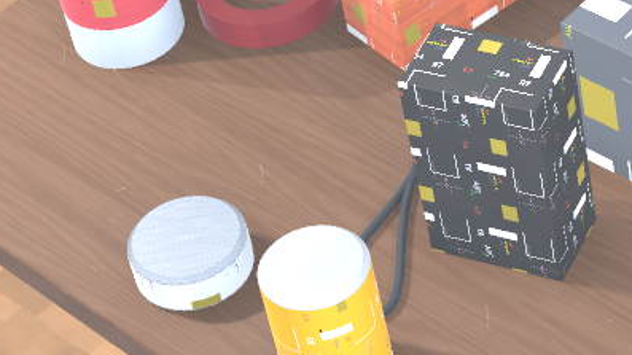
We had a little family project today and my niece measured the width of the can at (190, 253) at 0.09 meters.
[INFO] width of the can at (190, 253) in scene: 0.09 meters.
